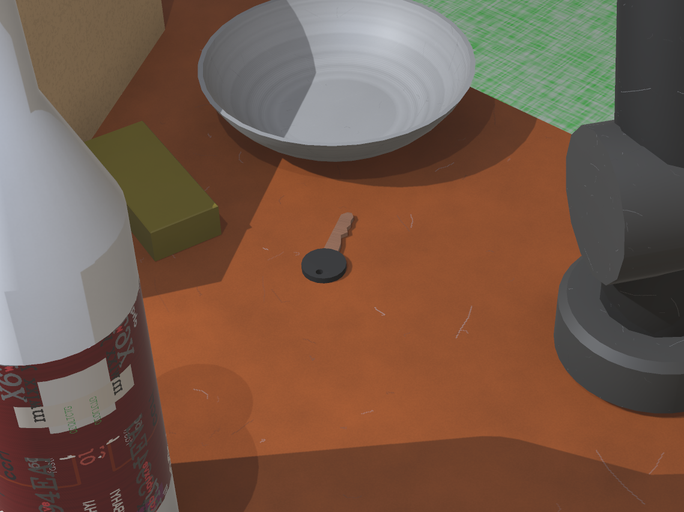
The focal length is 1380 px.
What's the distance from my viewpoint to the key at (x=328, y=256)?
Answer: The camera is 74.7 cm from the key at (x=328, y=256).
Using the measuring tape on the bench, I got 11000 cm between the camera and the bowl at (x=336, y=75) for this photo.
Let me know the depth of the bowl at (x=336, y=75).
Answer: That 11000 cm doesn't fit this picture. I'd estimate 87.5 cm.
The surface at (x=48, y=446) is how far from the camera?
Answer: I'd say 51.9 cm.
